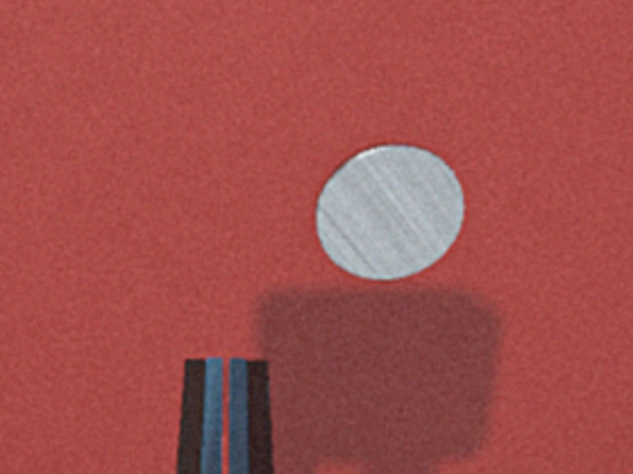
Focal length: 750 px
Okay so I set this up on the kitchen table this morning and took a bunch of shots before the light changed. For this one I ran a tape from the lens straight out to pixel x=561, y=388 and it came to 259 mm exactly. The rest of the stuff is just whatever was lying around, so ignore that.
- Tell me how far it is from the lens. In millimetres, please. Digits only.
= 259
